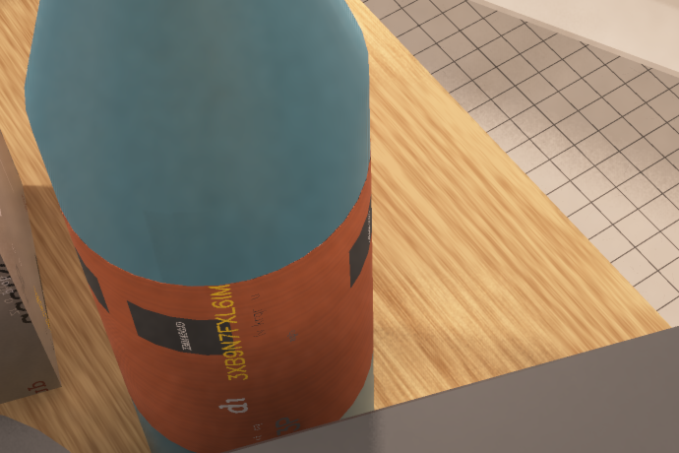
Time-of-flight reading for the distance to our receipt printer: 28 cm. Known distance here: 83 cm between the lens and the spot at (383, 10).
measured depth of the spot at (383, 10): 83 cm
